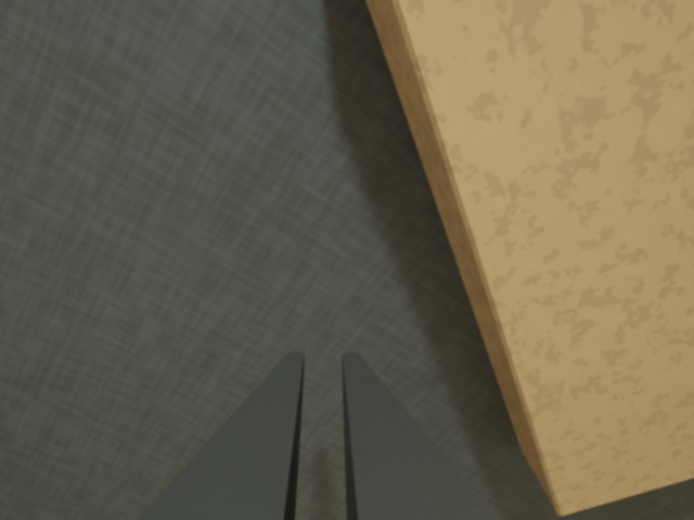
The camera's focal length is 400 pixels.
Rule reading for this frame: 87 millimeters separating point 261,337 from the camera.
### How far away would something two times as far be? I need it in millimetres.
It works out to 174 millimeters.

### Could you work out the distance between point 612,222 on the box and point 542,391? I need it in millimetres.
I get 32 millimeters.

